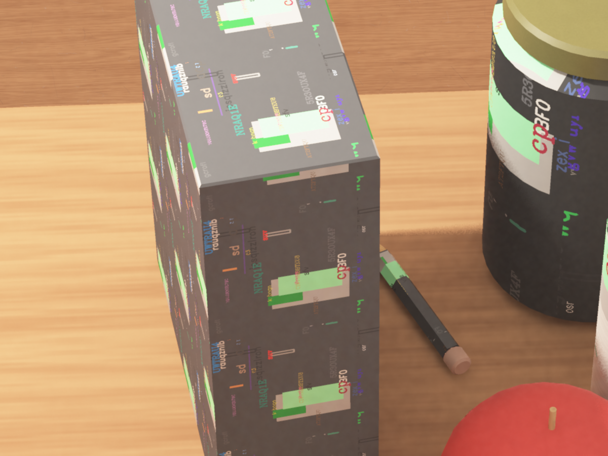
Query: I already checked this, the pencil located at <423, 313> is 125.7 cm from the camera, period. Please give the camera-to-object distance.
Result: 125.7 cm
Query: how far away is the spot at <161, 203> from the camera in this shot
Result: Around 121.3 cm
